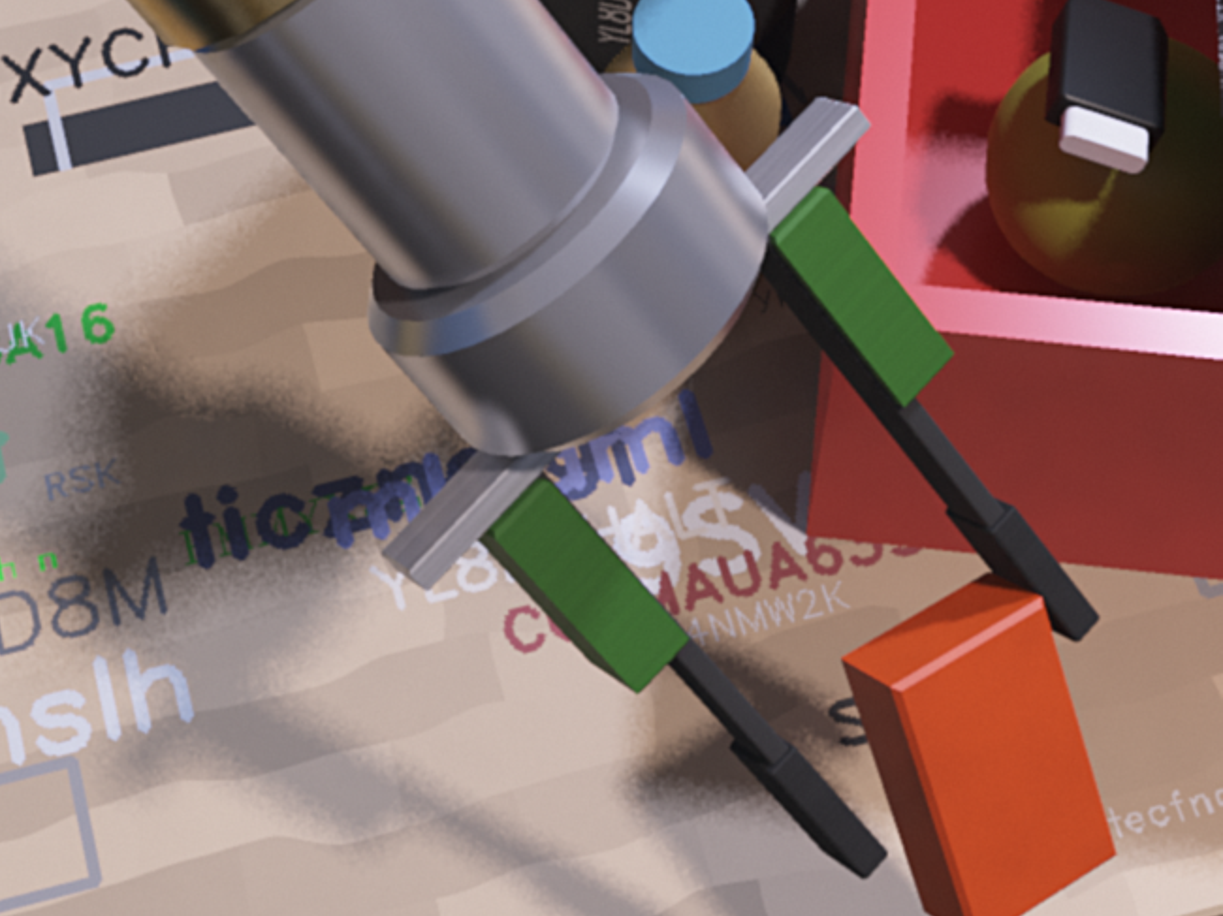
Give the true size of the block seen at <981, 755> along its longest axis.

7 centimeters

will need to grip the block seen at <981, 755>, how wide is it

4.3 centimeters

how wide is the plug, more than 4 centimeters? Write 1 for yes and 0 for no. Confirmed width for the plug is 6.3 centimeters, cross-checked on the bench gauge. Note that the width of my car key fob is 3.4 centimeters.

1

